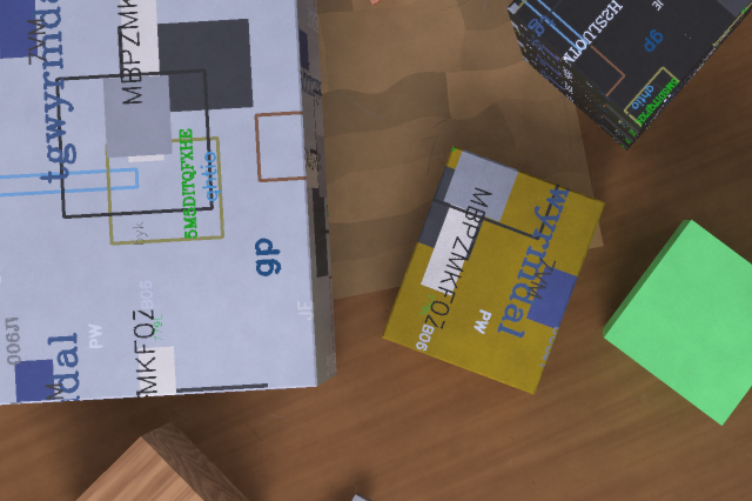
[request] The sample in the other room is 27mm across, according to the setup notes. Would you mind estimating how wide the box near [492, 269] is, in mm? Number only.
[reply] 68
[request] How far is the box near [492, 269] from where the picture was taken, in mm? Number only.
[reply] 811
